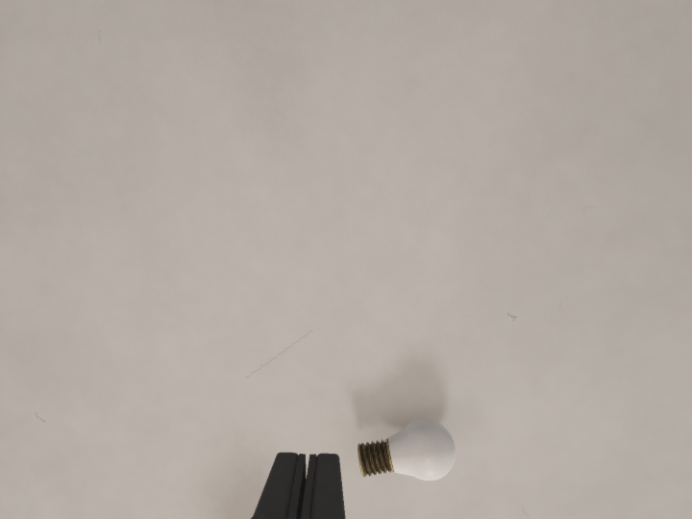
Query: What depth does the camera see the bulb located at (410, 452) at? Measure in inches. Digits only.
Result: 6.5
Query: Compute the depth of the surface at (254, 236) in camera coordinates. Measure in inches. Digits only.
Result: 6.4
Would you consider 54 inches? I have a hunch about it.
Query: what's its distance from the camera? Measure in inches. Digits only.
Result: 6.4
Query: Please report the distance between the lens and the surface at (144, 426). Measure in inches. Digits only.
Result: 7.4
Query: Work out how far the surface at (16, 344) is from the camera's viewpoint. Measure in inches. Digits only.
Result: 7
